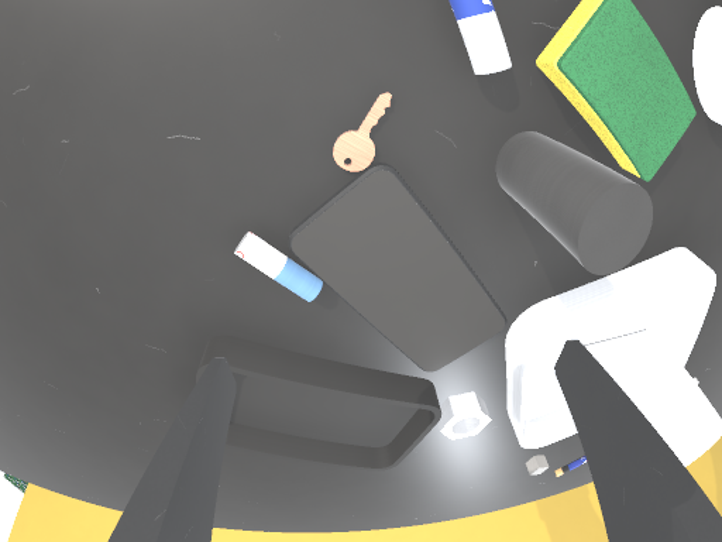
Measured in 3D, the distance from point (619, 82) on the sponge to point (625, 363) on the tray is 27.4 cm.
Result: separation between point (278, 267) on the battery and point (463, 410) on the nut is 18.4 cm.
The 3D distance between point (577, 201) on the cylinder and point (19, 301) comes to 37.1 cm.
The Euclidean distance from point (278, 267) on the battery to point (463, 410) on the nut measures 18.4 cm.
